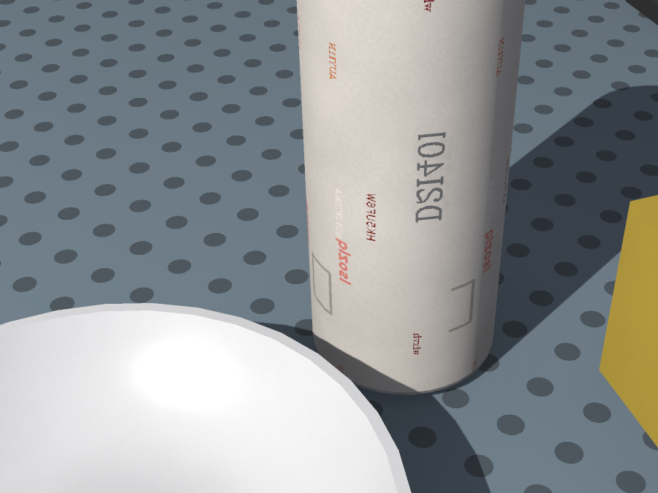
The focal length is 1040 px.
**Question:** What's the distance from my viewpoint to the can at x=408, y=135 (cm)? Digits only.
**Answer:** 23.5

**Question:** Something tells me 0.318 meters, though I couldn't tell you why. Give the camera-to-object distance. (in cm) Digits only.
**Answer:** 23.5

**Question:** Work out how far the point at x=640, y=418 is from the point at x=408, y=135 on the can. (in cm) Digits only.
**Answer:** 10.7

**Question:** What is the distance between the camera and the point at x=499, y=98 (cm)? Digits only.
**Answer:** 24

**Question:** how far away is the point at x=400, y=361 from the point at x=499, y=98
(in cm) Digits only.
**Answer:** 7.9

